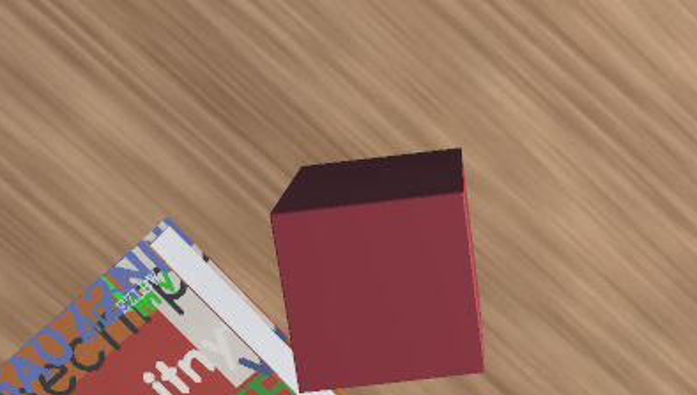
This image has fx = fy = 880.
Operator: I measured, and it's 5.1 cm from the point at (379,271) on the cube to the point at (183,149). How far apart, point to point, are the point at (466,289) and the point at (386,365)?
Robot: I get 1.8 cm.
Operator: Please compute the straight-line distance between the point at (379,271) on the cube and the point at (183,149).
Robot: According to the information above, 5.1 cm.
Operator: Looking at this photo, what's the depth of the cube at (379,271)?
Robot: That's 14 cm.
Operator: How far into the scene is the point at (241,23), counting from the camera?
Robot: That's 16.2 cm.
